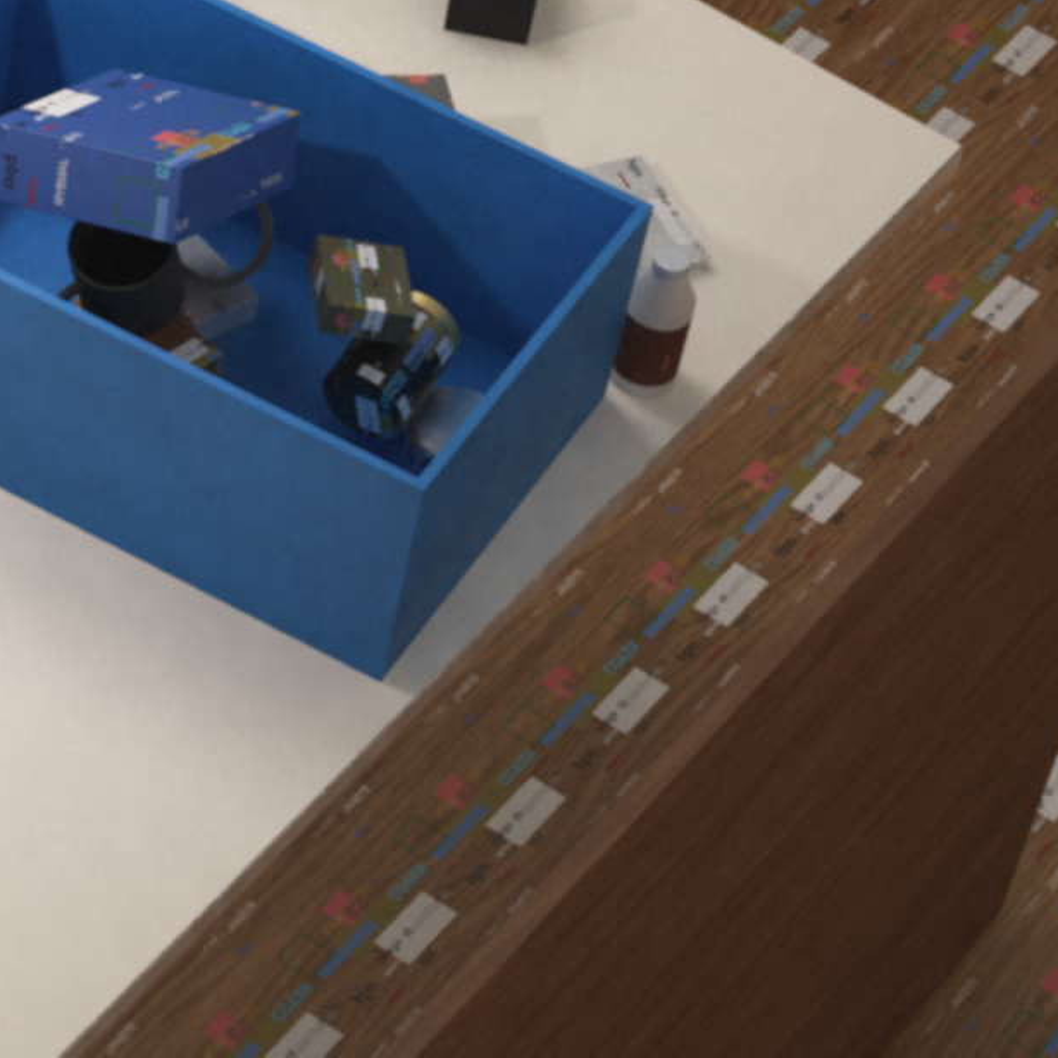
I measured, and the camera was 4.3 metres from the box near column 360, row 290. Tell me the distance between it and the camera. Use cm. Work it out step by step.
Depth = 430.0 cm (from the question)
So the depth is 430.0 cm.
